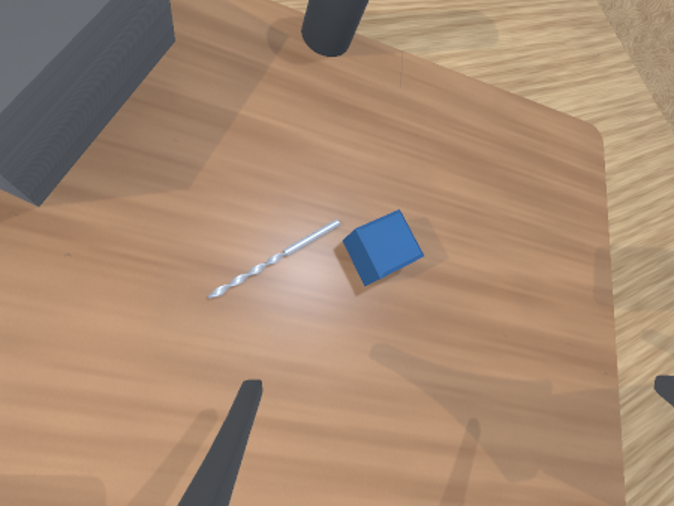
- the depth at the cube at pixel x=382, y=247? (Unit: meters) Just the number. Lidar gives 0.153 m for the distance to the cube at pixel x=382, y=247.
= 0.153
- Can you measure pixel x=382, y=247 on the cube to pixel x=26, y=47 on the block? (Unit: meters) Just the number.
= 0.123
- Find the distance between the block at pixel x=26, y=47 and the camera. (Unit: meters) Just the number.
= 0.112
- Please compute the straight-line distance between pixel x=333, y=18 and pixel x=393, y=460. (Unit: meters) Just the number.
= 0.178
